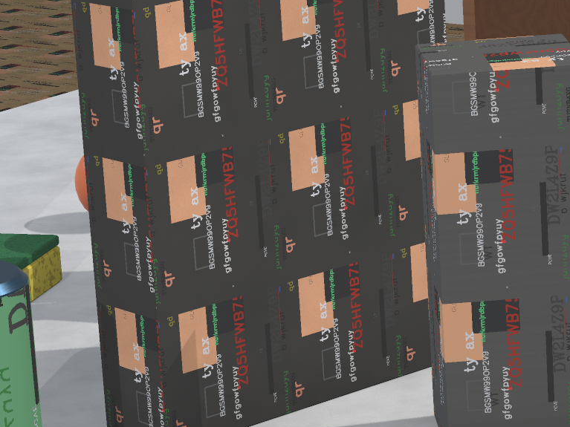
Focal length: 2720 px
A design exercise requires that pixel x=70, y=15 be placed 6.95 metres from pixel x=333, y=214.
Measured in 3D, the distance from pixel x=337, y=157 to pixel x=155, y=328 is 0.14 metres.
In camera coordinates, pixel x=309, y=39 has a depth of 1.39 metres.
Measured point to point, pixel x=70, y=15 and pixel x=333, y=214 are 6.02 metres apart.
